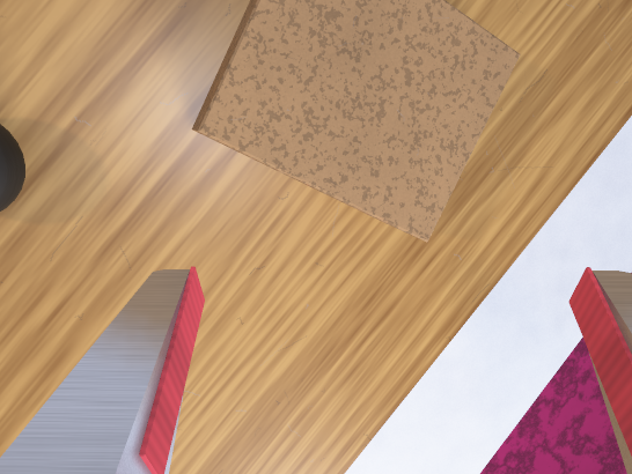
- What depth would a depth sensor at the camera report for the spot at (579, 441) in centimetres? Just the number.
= 127.9
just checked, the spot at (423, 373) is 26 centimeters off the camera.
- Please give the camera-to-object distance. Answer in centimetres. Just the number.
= 26
